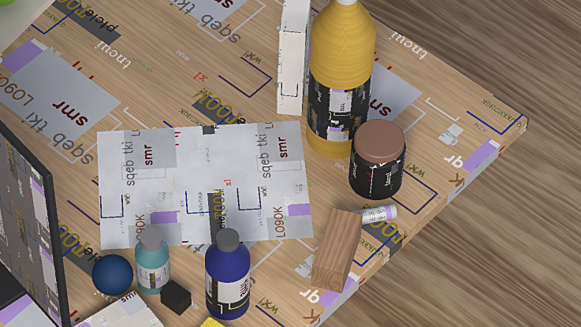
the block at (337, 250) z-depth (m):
2.52
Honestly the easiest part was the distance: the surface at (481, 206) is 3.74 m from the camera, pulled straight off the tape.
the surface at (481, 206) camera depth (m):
3.74
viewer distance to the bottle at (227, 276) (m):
2.42
